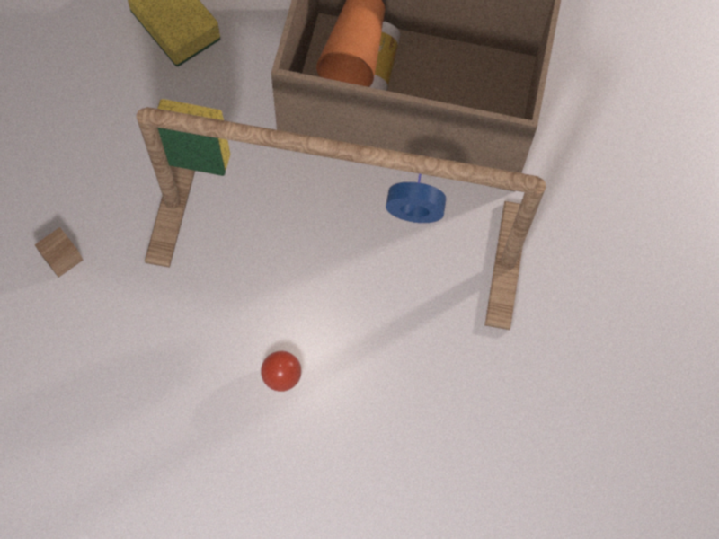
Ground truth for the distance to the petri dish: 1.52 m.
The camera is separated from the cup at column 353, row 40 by 1.37 m.
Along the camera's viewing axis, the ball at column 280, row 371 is 1.31 m out.
